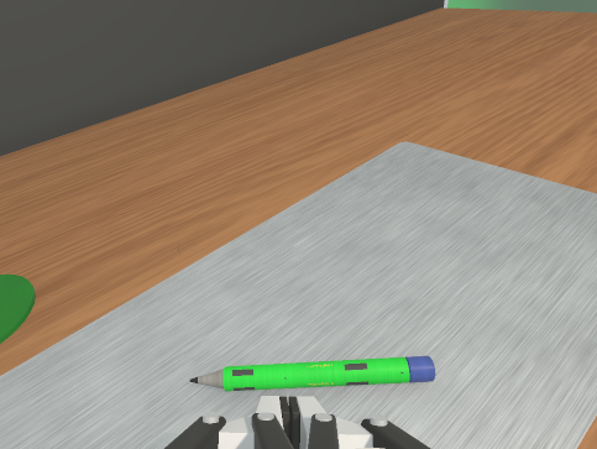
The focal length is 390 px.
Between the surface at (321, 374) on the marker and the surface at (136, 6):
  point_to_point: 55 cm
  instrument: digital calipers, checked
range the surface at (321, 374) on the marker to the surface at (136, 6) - 55 cm
